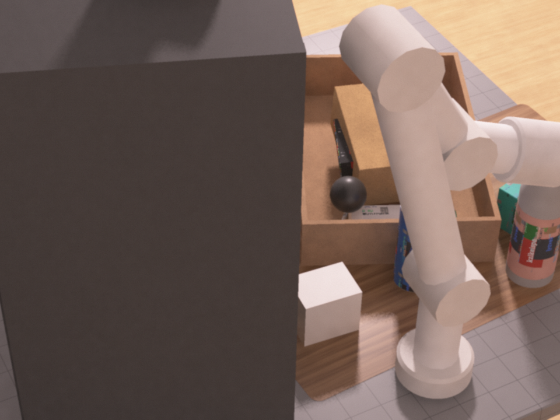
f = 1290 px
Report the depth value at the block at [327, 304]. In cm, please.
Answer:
157 centimeters.
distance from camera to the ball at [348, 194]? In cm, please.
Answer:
169 centimeters.
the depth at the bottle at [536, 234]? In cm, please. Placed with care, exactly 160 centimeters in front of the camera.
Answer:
160 centimeters.
